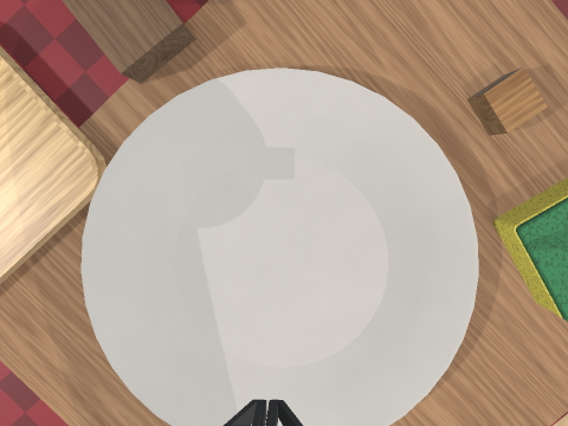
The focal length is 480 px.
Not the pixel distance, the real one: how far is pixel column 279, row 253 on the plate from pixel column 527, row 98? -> 169 mm
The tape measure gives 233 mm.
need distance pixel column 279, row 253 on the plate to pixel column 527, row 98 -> 233 mm
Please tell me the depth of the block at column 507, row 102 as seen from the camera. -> 364 mm
